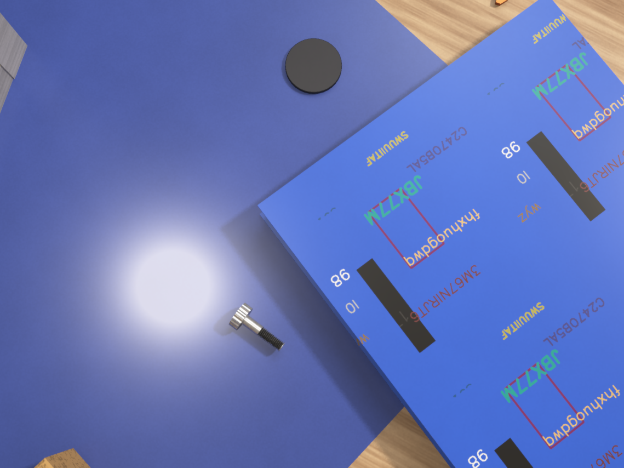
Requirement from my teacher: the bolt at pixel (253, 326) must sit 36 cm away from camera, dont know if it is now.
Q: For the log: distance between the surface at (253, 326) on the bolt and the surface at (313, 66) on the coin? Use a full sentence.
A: From the surface at (253, 326) on the bolt to the surface at (313, 66) on the coin it is 10 cm.
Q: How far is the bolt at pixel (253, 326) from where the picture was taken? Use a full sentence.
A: The bolt at pixel (253, 326) has a depth from the camera of 29.9 cm.
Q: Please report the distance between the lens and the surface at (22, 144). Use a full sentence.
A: Relative to the camera, the surface at (22, 144) sits at a depth of 31.5 cm.
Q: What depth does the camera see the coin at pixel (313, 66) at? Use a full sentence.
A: The z-distance from the camera to the coin at pixel (313, 66) is 32 cm.
